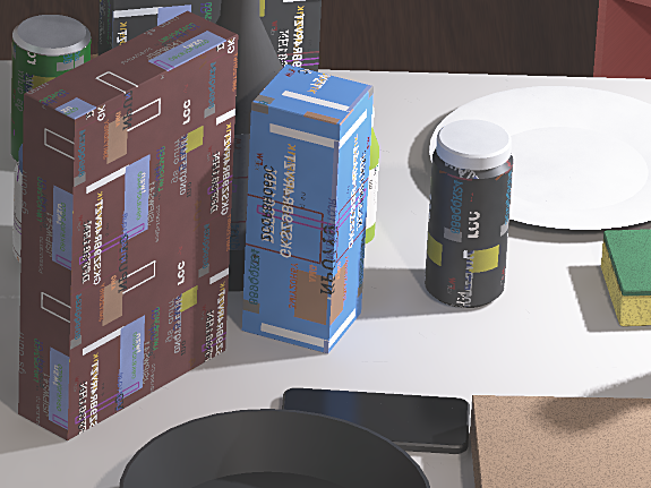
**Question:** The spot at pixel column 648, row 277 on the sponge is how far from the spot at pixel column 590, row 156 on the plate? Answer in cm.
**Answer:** My estimate is 25 cm.

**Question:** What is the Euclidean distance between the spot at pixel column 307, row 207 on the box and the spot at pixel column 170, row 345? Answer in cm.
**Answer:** About 15 cm, straight-line.

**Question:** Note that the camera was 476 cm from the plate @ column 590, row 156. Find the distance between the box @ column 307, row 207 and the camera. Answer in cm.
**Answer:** The camera is 442 cm from the box @ column 307, row 207.

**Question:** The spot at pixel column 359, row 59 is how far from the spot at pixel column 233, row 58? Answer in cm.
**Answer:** It comes to 203 cm.

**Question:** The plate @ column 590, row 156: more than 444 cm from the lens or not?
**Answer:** Yes.

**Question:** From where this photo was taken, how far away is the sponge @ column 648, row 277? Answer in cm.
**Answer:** The camera is 454 cm from the sponge @ column 648, row 277.

